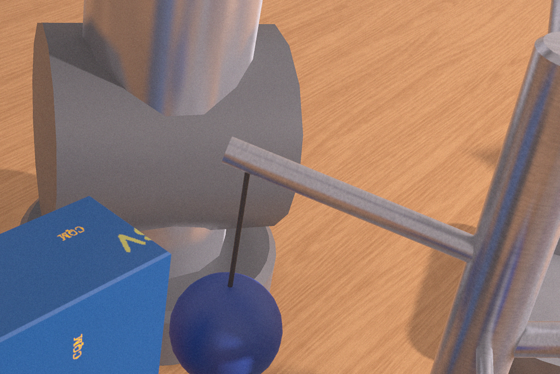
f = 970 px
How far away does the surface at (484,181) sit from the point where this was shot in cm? ~66.5 centimeters
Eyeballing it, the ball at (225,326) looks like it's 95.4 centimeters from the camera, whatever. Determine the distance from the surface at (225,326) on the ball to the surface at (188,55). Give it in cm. ~12.2 centimeters
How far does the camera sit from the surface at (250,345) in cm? ~34.8 centimeters
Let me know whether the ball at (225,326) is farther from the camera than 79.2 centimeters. no
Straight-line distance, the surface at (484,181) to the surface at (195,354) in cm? ~36.6 centimeters
